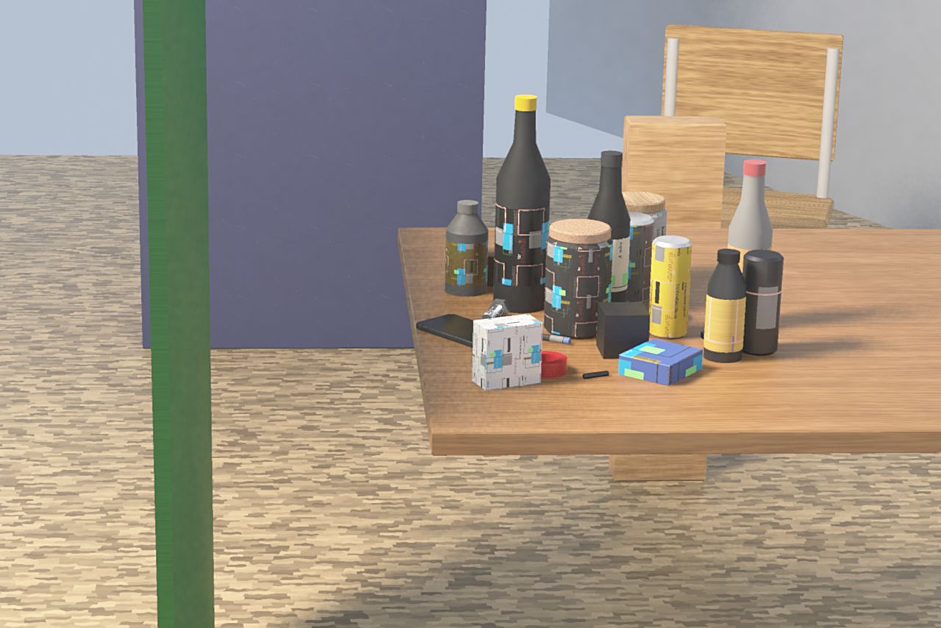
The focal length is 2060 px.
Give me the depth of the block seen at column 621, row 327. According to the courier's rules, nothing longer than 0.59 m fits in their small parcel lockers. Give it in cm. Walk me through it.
Actual size ≈ 6.8 cm
Opposite edges: (597, 330), (649, 330)
Apparent size = 649 − 597 = 52 px
Depth = focal length × actual size / apparent size = 2060 × 6.8 / 52 = 269.4 cm
